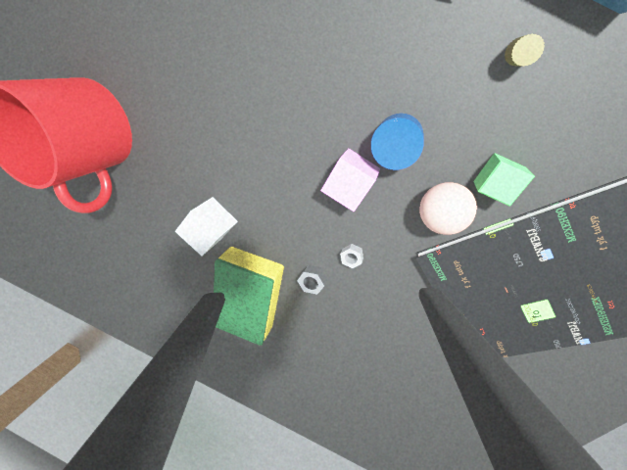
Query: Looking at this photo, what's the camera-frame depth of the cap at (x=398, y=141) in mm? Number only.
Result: 220
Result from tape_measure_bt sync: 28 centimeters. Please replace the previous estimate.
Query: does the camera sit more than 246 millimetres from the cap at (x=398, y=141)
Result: yes
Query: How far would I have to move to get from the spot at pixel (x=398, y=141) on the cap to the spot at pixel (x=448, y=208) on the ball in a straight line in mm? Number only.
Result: 75
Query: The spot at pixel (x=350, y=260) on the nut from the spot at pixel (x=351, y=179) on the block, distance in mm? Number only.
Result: 121
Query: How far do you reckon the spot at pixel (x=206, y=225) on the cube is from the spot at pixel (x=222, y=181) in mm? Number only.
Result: 62
